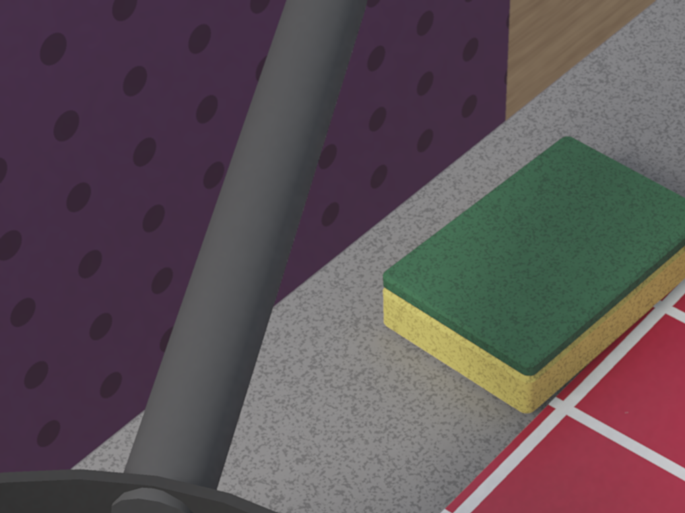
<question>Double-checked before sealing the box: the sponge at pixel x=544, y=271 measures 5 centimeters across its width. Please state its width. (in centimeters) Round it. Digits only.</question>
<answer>5</answer>
